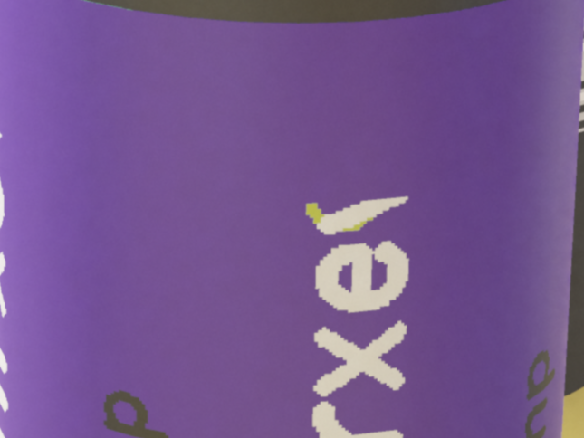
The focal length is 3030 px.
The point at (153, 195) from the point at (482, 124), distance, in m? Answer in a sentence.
Going straight from the point at (153, 195) to the point at (482, 124) covers 0.035 m.

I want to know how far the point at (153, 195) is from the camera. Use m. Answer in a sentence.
The point at (153, 195) is at a depth of 0.315 m.

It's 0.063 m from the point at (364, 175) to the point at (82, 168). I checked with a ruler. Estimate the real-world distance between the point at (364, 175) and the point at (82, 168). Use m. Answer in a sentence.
The segment joining the point at (364, 175) and the point at (82, 168) has a length of 0.063 m.

